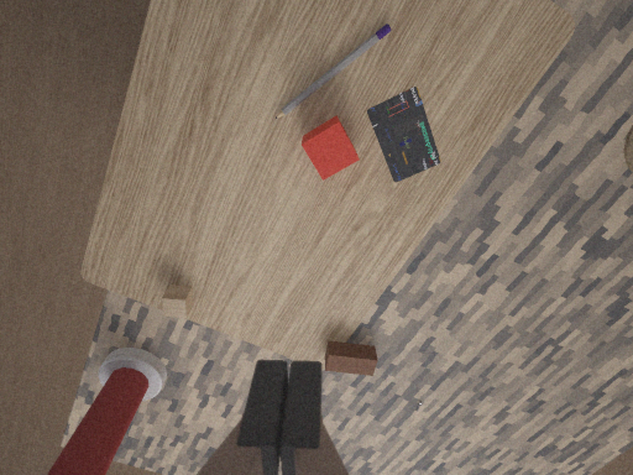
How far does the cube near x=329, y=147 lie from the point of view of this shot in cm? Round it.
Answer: 34
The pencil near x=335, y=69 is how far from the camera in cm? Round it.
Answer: 34
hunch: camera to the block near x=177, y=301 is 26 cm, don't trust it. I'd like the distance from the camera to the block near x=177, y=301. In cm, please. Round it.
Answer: 44
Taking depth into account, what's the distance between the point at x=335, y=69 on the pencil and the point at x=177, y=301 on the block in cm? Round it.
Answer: 32
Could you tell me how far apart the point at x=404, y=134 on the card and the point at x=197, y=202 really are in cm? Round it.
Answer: 24
